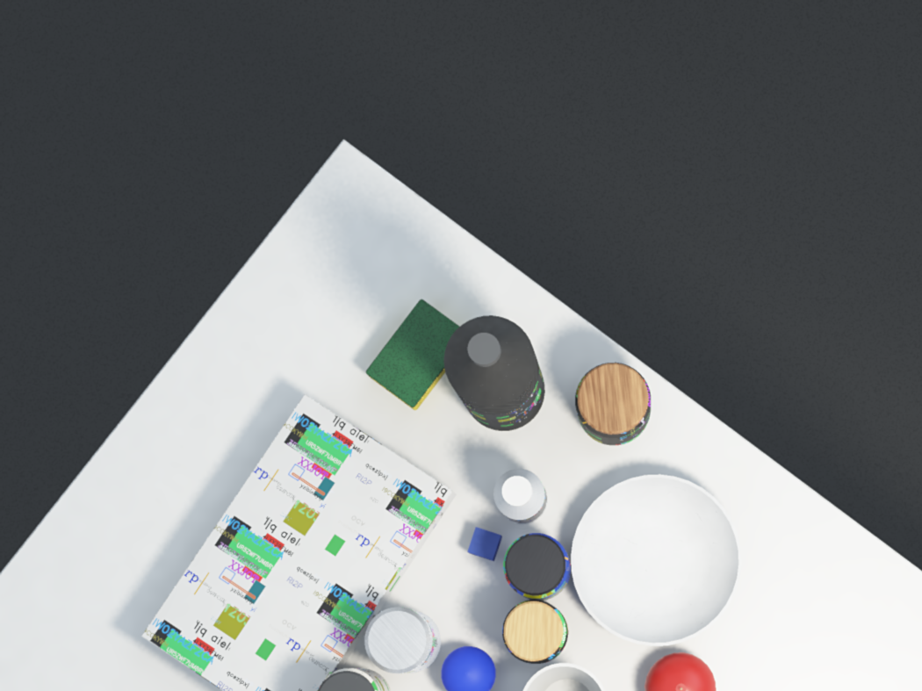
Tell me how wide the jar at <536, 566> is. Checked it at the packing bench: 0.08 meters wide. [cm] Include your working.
True size ≈ 8.0 cm (as stated)
So the width is 8.0 cm.
